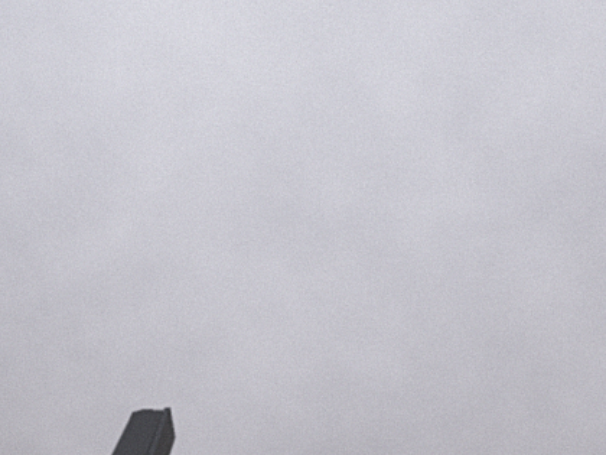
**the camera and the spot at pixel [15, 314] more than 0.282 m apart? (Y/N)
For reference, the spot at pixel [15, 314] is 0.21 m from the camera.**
N

